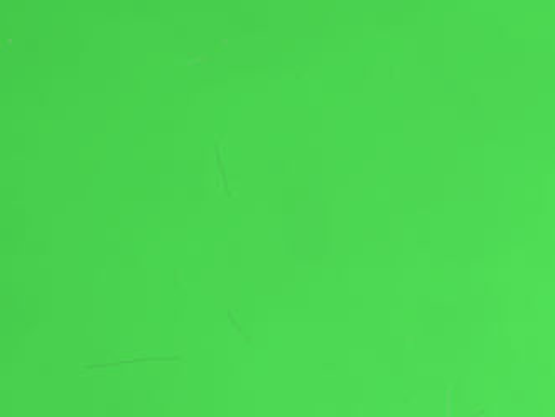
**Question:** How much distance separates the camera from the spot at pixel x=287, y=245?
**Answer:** 36 centimetres

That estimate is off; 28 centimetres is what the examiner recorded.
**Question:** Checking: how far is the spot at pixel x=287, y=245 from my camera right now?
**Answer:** 28 centimetres

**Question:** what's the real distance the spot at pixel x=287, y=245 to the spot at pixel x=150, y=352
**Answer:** 5 centimetres

